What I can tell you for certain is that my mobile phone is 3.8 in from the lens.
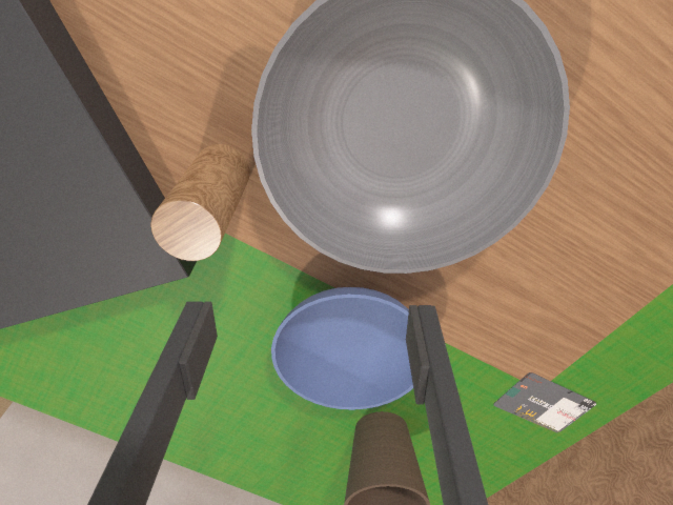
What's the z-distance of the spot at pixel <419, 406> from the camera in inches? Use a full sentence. The range from the camera to the spot at pixel <419, 406> is 18.1 in.
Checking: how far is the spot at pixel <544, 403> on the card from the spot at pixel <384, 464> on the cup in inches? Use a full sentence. The 3D distance between the spot at pixel <544, 403> on the card and the spot at pixel <384, 464> on the cup comes to 6.8 in.
